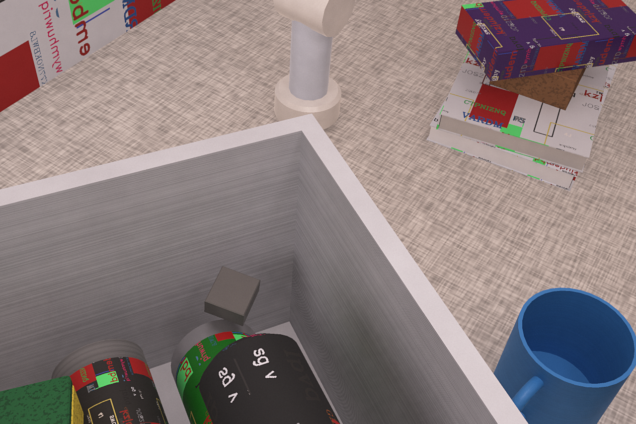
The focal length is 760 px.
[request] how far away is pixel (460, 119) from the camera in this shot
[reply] Roughly 31.7 in.
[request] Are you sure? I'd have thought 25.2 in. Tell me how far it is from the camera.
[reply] Approximately 31.7 in.
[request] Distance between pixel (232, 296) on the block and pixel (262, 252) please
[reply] Around 2.3 in, point to point.
